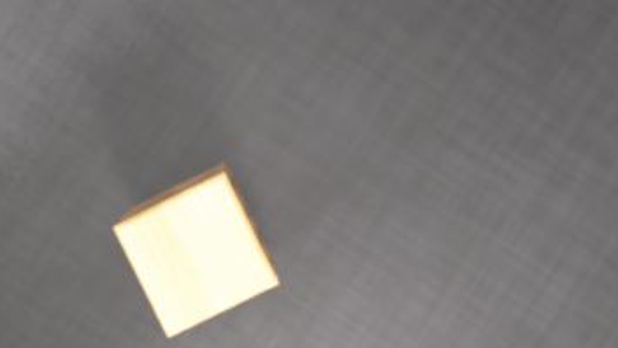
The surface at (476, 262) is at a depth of 10.9in.
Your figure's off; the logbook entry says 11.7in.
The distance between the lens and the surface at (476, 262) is 11.7in.
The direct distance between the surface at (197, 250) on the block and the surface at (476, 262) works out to 5.5in.
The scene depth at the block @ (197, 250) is 9in.
